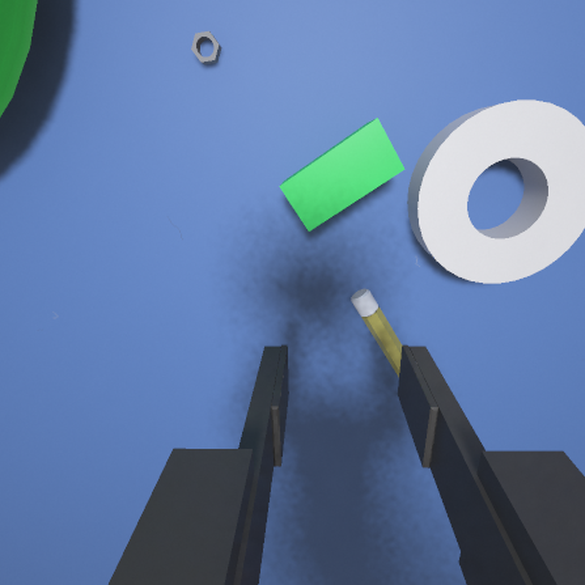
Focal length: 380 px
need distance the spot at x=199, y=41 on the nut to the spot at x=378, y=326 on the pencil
About 14.3 cm
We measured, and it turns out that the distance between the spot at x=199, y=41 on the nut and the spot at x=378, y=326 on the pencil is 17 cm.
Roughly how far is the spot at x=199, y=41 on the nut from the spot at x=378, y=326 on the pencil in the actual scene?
17 cm
